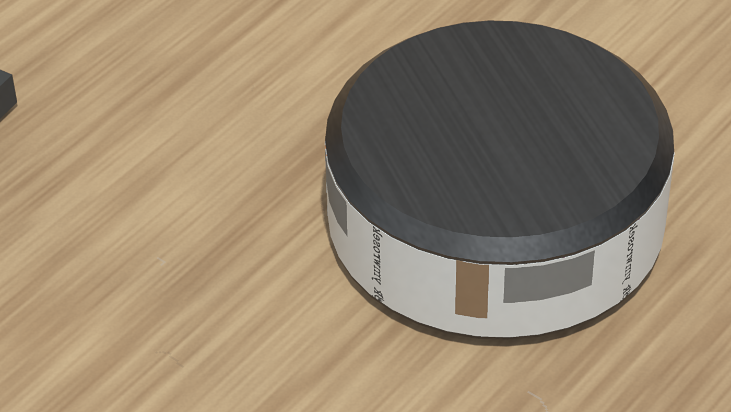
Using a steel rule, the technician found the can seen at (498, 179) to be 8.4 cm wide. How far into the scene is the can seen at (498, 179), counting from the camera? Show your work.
Actual size = 8.4 cm (as stated)
Endpoints: (326, 174), (670, 185)
Size in the image = √((670 - 326)² + (185 - 174)²) = 344 px
Focal length ≈ 2100 px
Distance from the camera = focal length · actual size / size in the image = 2100 · 8.4 / 344 = 51.3 cm
